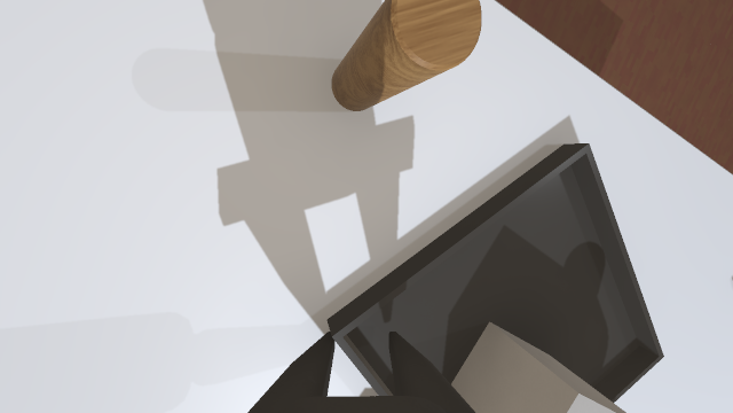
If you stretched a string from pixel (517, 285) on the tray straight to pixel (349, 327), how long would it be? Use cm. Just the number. 10.4
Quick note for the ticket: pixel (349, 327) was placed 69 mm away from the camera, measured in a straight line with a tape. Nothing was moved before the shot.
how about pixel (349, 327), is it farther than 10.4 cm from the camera no
